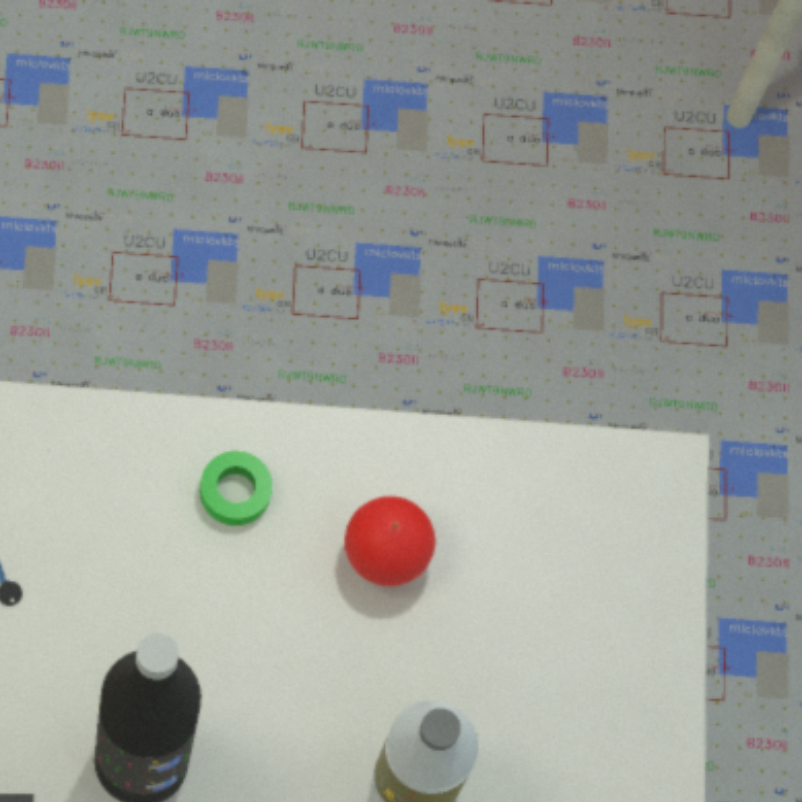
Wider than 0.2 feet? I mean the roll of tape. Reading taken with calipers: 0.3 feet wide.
yes

